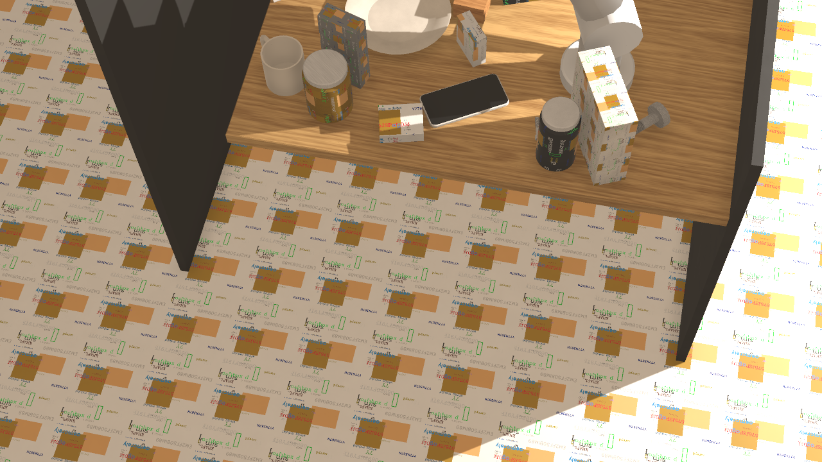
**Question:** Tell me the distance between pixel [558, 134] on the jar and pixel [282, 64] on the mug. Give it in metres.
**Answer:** Estimated: 0.58 m.

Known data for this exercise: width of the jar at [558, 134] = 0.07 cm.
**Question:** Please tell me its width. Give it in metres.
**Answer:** That 0.07 cm doesn't fit this picture. I'd estimate 0.07 m.

